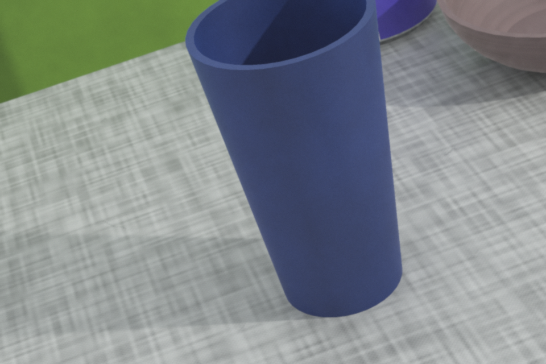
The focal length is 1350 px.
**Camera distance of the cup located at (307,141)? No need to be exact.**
18 inches

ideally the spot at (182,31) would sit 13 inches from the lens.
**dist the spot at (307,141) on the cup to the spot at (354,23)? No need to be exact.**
2 inches

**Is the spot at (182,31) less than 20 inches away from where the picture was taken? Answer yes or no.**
no

